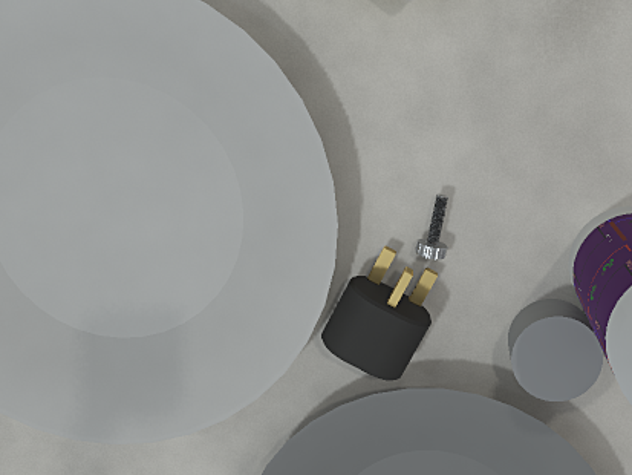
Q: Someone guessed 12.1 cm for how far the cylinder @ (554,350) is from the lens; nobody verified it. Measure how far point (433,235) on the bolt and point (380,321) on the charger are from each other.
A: roughly 4.7 cm
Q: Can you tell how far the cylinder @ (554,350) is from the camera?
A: roughly 36.6 cm
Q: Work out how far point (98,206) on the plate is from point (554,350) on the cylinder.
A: roughly 22.3 cm
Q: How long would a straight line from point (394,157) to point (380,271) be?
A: roughly 5.4 cm
